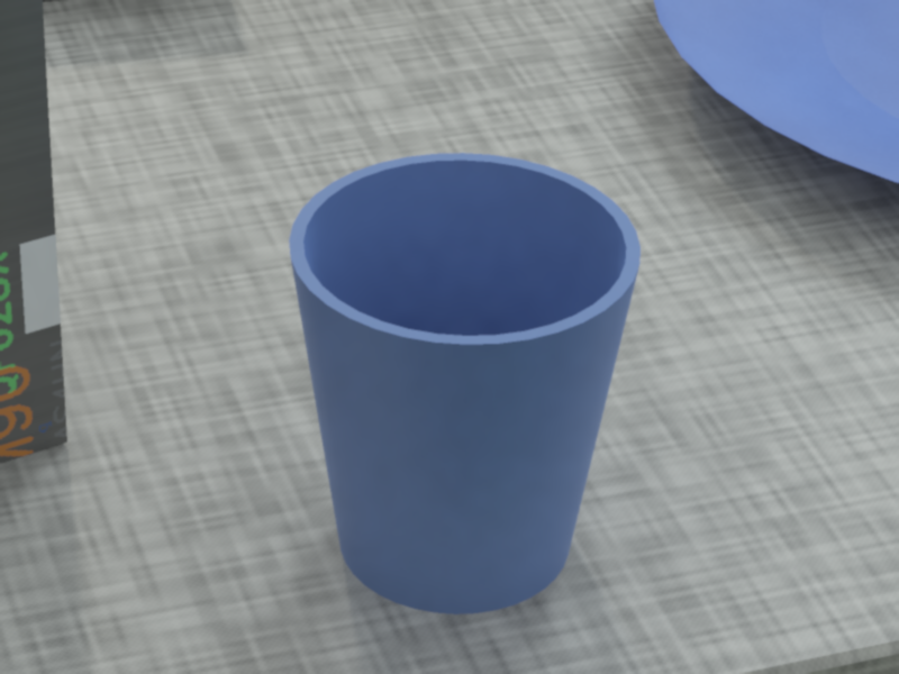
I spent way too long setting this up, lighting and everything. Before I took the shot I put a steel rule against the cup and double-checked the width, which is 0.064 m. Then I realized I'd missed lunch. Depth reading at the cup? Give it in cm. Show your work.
True size: about 6.4 cm (as stated)
Edge pixels: (306, 344), (601, 417)
Size in the image = sqrt((601 - 306)^2 + (417 - 344)^2) = 304 px
Focal length: about 3010 px
Depth = focal length * true size / size in the image = 3010 * 6.4 / 304 = 63.4 cm
